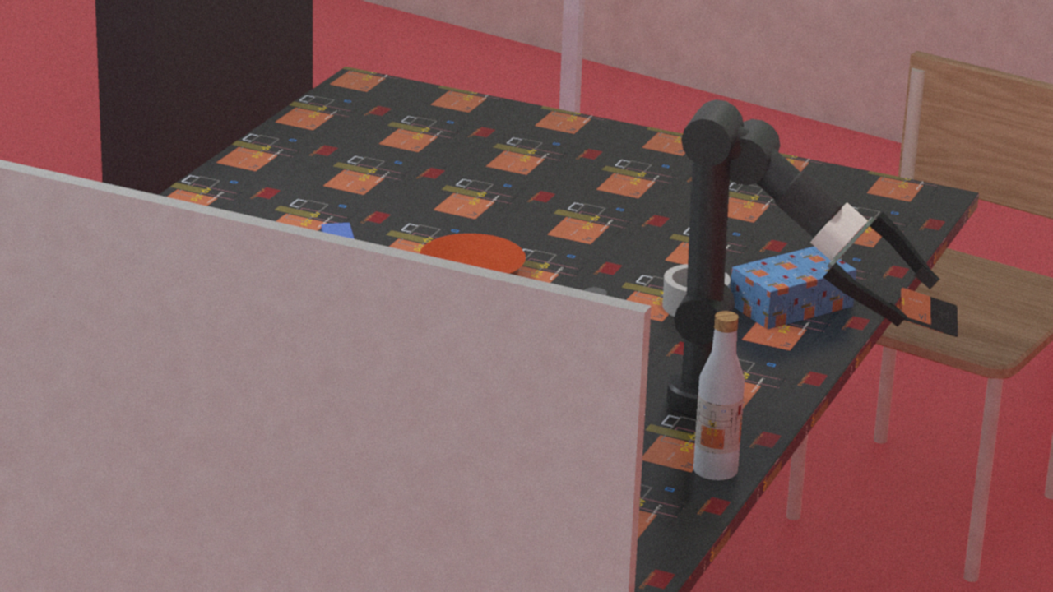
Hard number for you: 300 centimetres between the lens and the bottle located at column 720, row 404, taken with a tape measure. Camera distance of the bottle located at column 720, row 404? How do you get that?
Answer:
Depth ≈ 300.0 cm (your figure)
So the depth is 300.0 cm.
